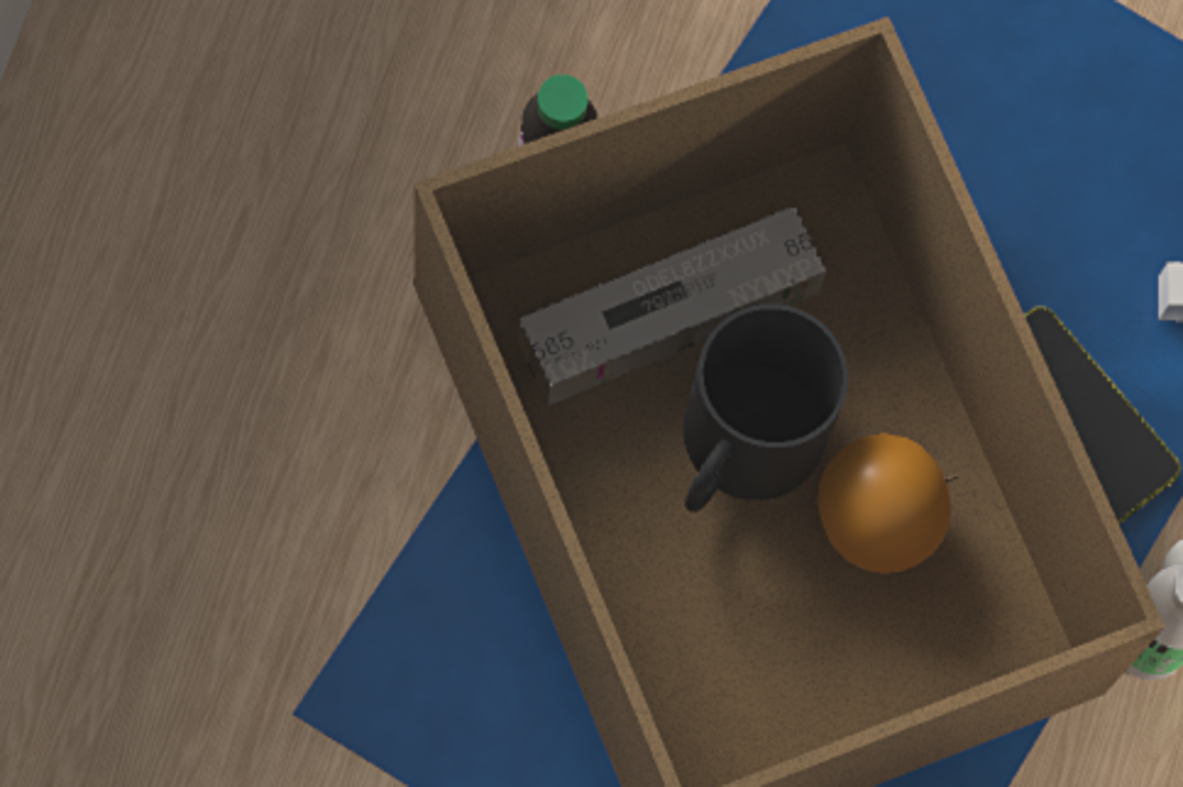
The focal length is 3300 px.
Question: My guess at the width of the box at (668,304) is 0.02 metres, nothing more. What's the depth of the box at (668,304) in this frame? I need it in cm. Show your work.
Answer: True size ≈ 5.4 cm
Endpoints: (654, 265), (687, 346)
Size in pixels = √((687 - 654)² + (346 - 265)²) = 87 px
Distance = focal length × true size / size in pixels = 3300 × 5.4 / 87 = 204.8 cm
